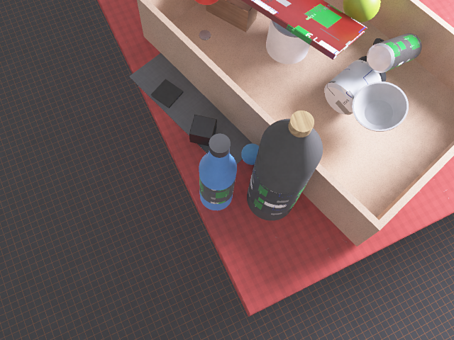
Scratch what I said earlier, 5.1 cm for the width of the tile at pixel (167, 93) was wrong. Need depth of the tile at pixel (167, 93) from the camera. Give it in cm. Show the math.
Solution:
Real size ≈ 4.6 cm
Endpoints: (158, 86), (175, 100)
Apparent size = √((175 − 158)² + (100 − 86)²) = 22 px
Focal length ≈ 480 px
Distance = focal length × real size / apparent size = 480 × 4.6 / 22 = 100.4 cm
